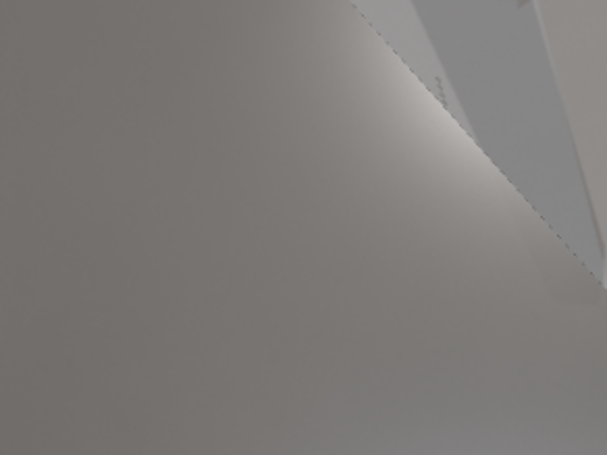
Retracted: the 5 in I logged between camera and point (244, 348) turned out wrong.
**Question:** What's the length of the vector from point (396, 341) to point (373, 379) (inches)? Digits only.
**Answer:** 0.3

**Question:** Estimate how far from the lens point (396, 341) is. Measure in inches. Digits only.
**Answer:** 6.4

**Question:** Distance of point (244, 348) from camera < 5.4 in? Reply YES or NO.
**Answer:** NO

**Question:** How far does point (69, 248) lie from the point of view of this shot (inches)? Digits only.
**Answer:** 6.4

